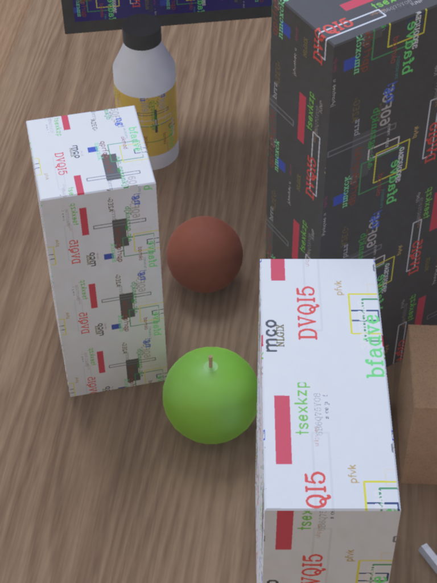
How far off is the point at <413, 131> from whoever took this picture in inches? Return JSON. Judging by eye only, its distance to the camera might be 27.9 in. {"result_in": 29.1}
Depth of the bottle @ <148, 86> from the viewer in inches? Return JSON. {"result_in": 38.8}
